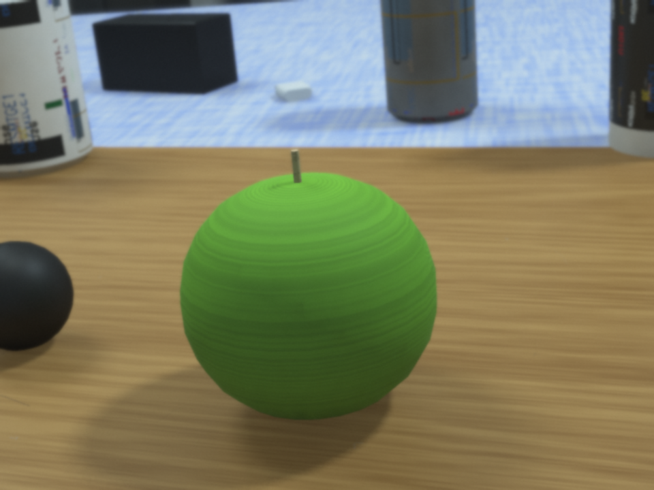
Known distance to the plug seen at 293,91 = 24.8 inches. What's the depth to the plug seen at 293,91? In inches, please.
24.8

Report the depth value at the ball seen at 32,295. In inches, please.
11.8

